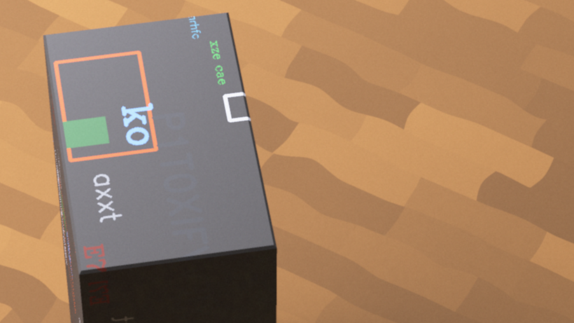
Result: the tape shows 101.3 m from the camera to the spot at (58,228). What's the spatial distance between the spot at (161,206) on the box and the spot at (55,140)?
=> 7.2 cm.
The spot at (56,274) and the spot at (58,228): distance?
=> 2.1 cm.
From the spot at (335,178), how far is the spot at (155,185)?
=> 22.1 cm.
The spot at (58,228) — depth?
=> It looks closer to 101.3 cm, so I'd double-check that 101.3 m.
